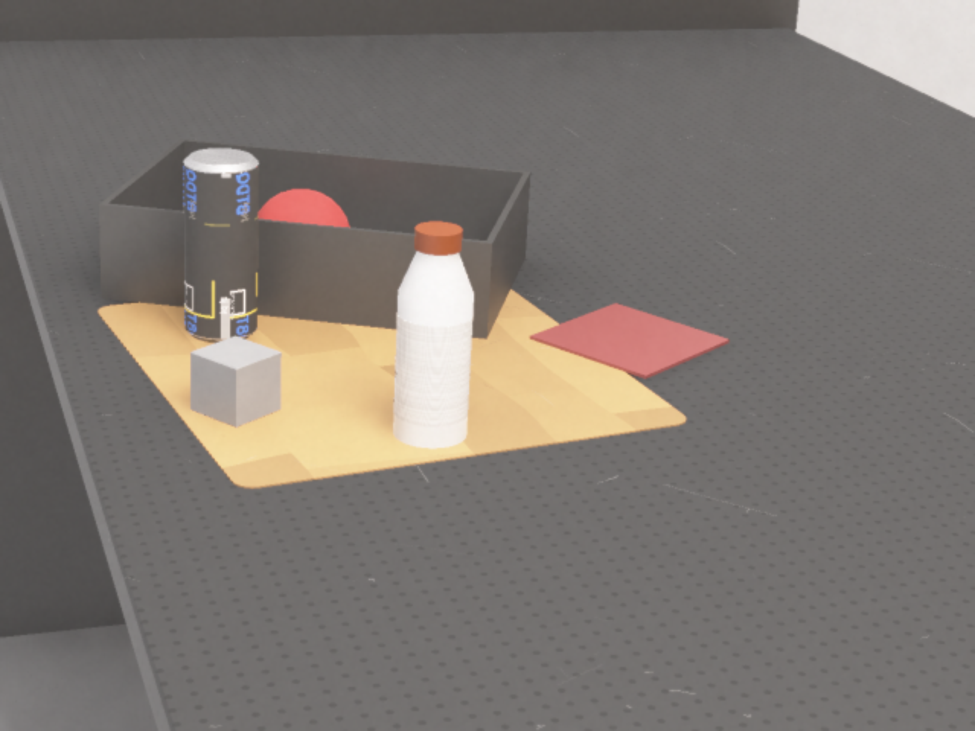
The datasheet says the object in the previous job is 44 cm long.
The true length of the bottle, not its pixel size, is 15 cm.
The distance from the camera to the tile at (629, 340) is 145 cm.
